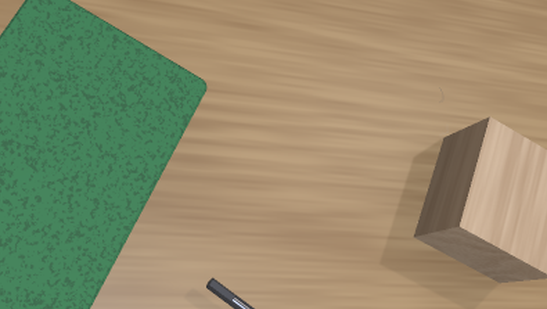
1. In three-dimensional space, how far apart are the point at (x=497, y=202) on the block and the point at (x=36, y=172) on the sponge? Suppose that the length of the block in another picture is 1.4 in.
Roughly 6.6 in in a straight line.
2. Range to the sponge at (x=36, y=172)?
I'd estimate 6.8 in.
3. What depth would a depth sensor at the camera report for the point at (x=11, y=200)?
About 6.6 in.
